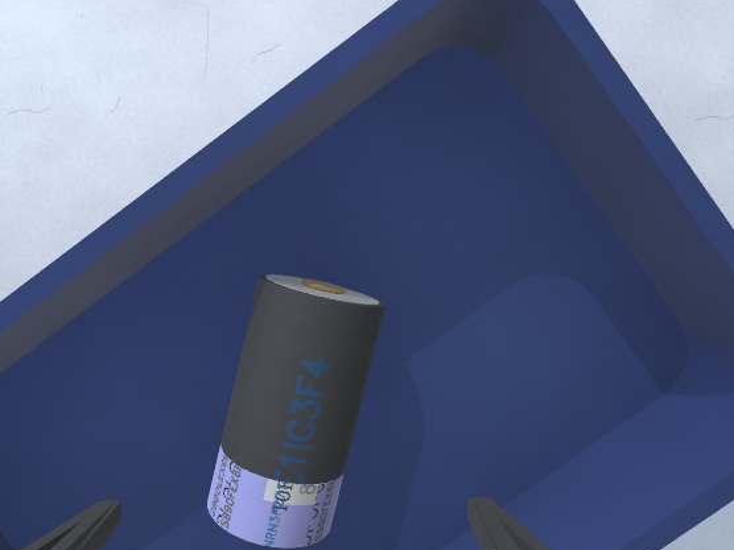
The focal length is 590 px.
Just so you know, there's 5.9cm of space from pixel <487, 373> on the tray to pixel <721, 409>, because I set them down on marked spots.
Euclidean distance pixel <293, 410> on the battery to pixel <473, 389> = 6cm.
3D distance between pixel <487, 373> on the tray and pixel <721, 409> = 5.9cm.
